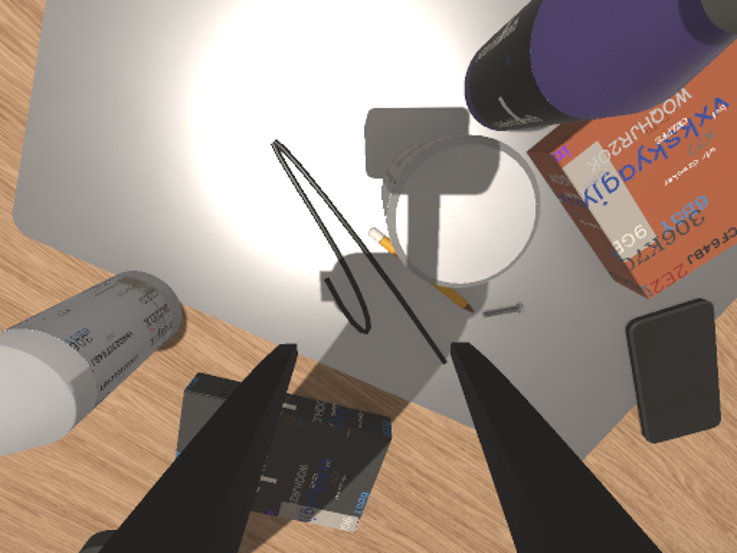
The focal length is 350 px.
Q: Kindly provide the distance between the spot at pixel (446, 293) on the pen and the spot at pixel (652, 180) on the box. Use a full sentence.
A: The 3D distance between the spot at pixel (446, 293) on the pen and the spot at pixel (652, 180) on the box comes to 154 millimetres.
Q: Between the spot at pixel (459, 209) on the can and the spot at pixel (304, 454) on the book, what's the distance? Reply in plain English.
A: Straight-line distance, the spot at pixel (459, 209) on the can to the spot at pixel (304, 454) on the book: 274 millimetres.
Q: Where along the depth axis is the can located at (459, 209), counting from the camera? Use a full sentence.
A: The can located at (459, 209) is at a depth of 166 millimetres.
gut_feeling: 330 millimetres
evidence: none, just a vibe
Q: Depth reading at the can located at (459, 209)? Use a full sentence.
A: Measured from the camera, the can located at (459, 209) is 166 millimetres away.
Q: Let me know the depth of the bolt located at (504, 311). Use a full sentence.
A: The scene depth at the bolt located at (504, 311) is 298 millimetres.
